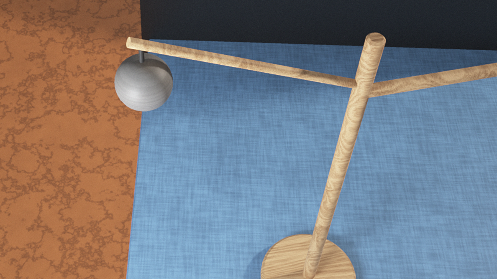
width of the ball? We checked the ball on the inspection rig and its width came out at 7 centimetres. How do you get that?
True size = 7.0 cm (as stated)
So the width is 7.0 cm.
